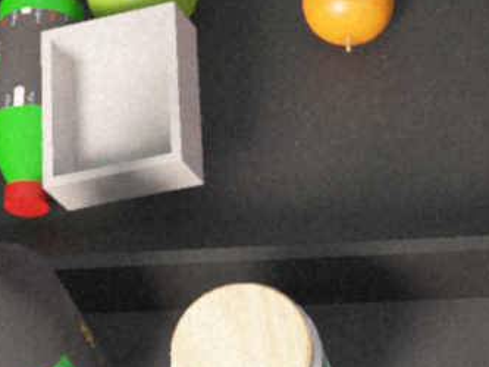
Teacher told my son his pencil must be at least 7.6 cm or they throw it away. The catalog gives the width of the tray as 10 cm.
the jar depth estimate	114 cm
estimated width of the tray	10 cm
